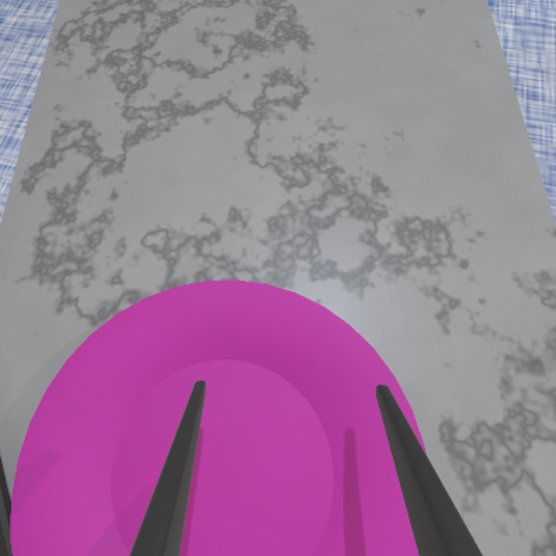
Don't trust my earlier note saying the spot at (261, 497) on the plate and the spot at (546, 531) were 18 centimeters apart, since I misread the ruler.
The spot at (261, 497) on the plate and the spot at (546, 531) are 12 centimeters apart.
